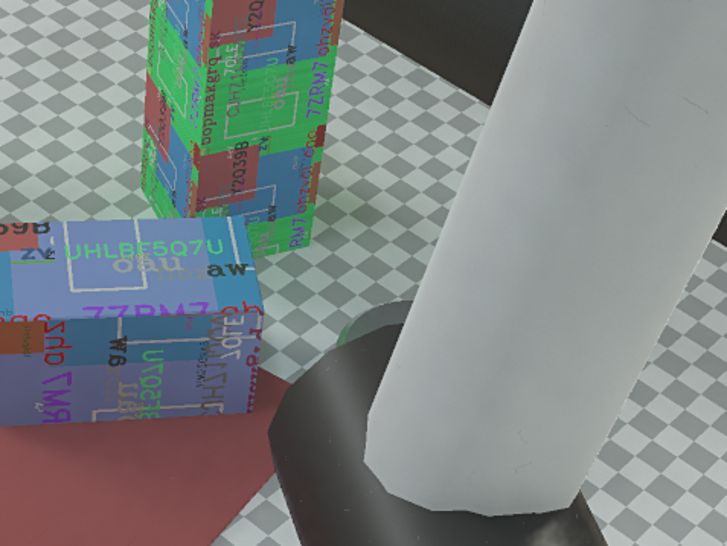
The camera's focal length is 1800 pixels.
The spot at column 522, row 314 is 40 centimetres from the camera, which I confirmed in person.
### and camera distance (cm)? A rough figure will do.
40 centimetres

